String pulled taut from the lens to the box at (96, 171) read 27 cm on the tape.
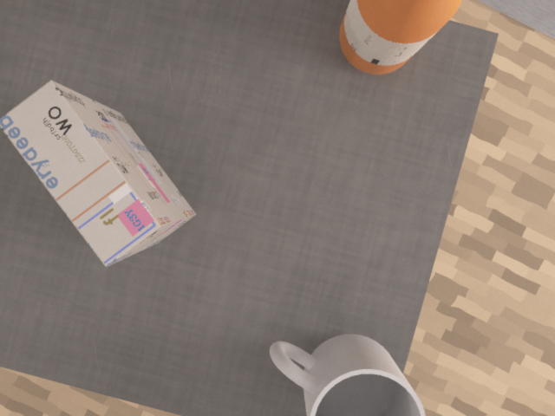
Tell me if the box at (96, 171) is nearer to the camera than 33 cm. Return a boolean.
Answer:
true
